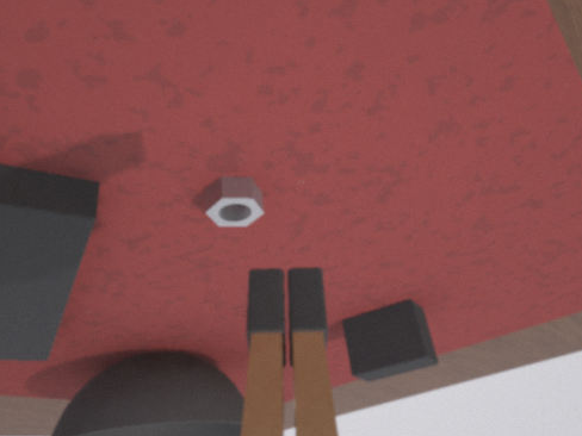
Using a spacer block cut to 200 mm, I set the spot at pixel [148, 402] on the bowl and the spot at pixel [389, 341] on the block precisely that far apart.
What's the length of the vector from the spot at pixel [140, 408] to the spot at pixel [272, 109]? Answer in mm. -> around 282 mm
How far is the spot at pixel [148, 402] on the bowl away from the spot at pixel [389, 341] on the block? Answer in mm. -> 200 mm
